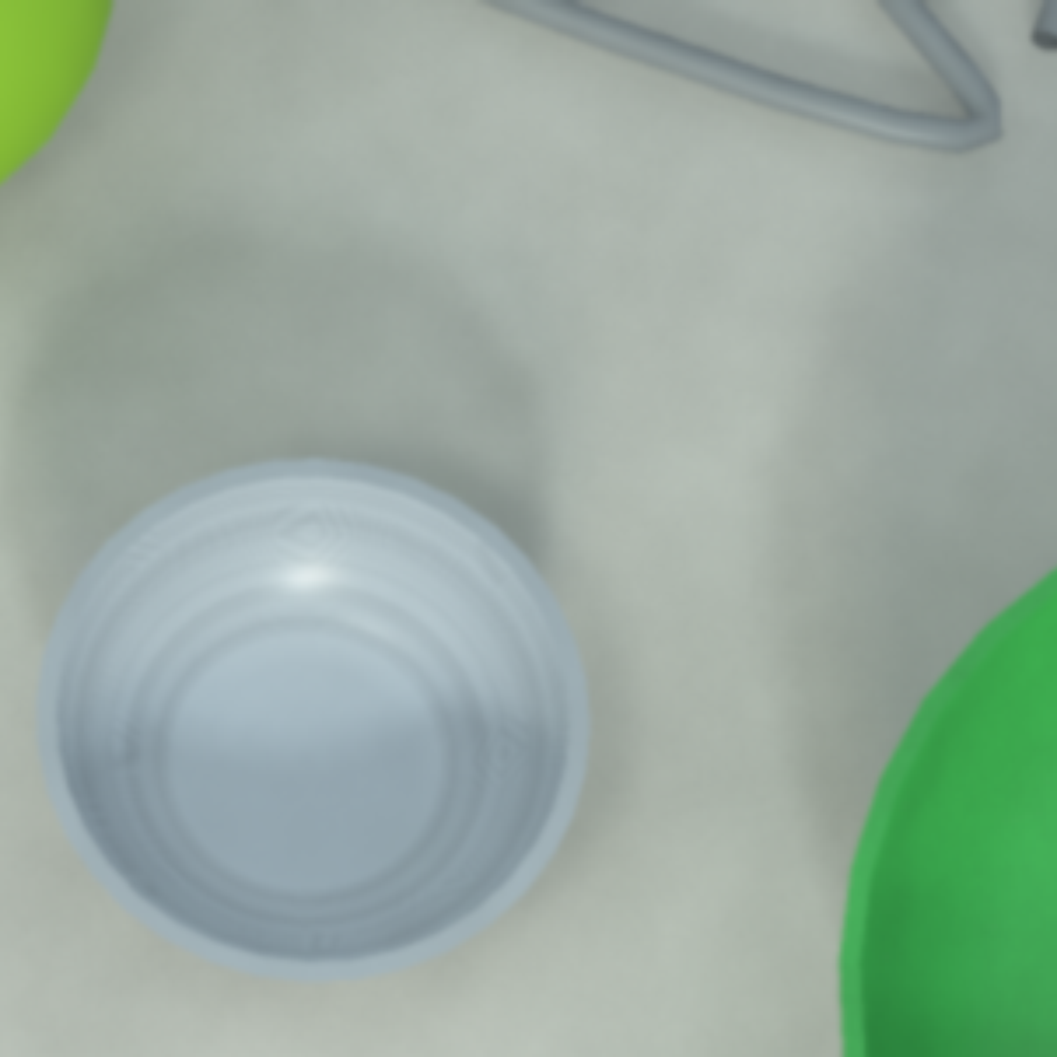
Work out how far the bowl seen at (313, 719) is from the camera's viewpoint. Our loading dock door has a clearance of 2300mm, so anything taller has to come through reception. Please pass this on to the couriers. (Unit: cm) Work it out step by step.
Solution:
Physical size ≈ 8.2 cm
Edge pixels: (69, 599), (557, 843)
Apparent size = √((557 - 69)² + (843 - 599)²) = 546 px
Focal length ≈ 3860 px
Distance = focal length · physical size / apparent size = 3860 · 8.2 / 546 = 58.0 cm
